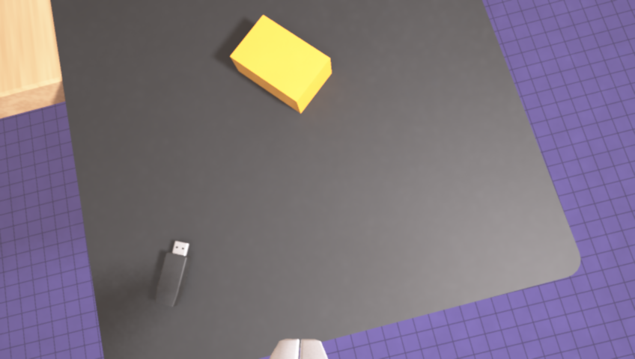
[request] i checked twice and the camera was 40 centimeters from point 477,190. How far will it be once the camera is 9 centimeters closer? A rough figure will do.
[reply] 31 centimeters
